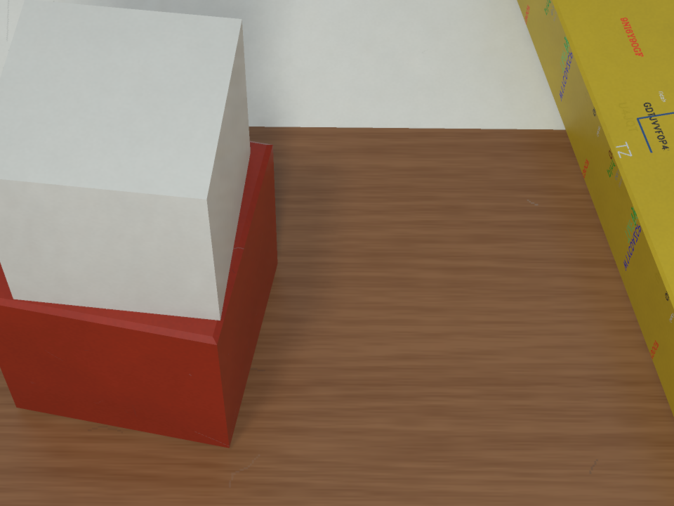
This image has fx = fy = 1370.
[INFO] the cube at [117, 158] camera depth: 9.8 inches
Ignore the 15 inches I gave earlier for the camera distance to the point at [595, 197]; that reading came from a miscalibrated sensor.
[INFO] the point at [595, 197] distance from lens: 14.2 inches
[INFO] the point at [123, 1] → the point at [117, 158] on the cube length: 6.4 inches
